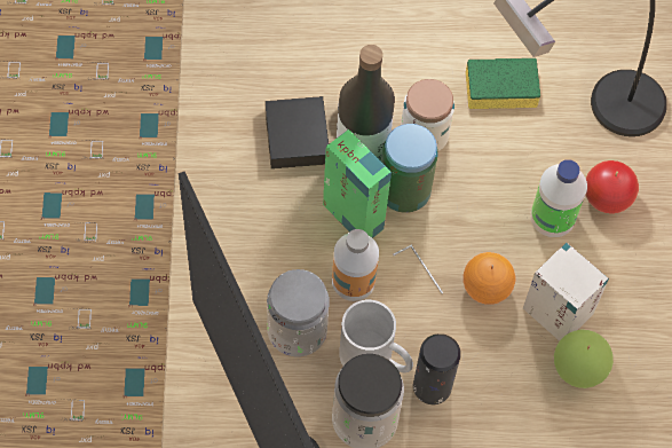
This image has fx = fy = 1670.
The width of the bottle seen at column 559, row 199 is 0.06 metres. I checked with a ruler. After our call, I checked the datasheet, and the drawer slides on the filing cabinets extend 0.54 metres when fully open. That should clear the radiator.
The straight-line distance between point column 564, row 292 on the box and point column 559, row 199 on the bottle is 0.14 metres.
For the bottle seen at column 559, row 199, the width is 0.06 metres.
